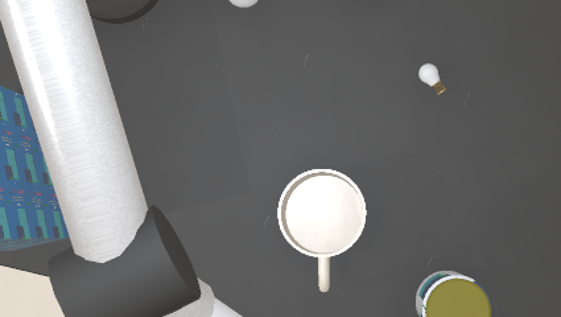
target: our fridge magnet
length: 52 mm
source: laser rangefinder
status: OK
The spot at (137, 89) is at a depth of 1185 mm.
